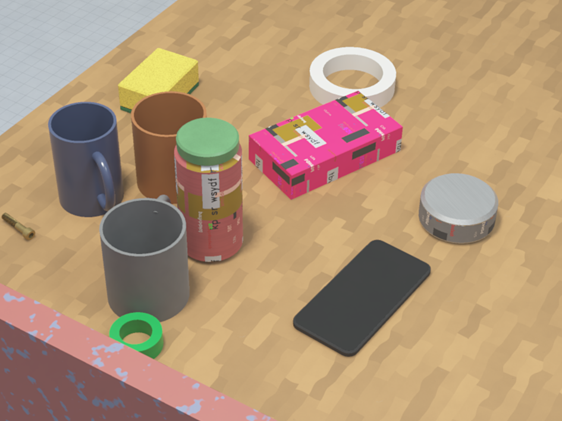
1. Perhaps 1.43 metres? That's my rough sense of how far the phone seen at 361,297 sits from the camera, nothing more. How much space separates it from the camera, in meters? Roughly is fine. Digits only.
1.19
